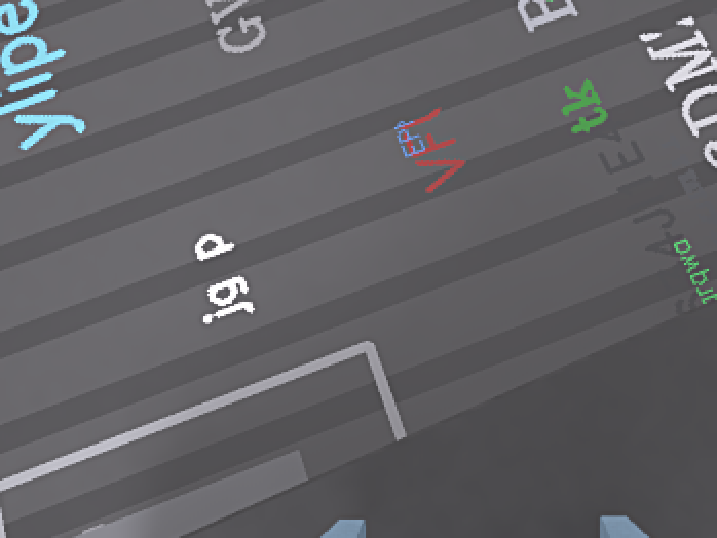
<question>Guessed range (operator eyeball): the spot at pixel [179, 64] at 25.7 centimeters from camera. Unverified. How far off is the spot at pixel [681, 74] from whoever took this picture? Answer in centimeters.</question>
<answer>19.4 cm</answer>
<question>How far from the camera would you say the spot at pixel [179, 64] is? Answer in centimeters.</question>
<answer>22.5 cm</answer>
